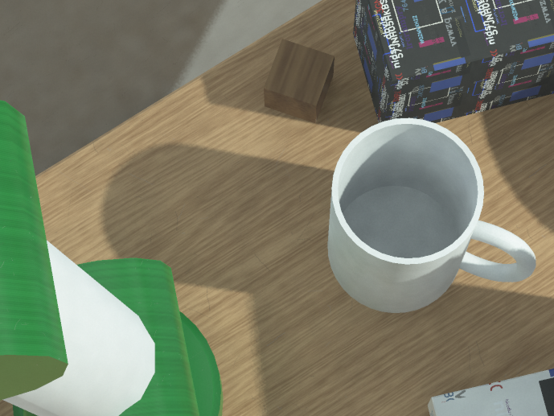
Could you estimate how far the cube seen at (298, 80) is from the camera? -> 94.5 cm
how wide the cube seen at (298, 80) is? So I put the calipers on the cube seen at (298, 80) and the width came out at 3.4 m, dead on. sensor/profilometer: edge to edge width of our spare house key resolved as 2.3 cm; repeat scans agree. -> It looks closer to 3.4 cm, so I'd double-check that 3.4 m.
